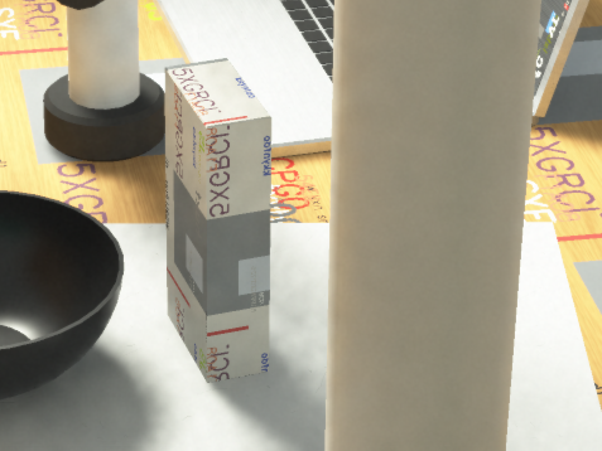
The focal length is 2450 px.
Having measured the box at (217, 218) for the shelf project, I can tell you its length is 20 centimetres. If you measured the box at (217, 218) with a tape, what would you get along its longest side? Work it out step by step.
True span: about 20.0 cm (from the question)
There's nothing to calculate: the length is 20.0 cm.
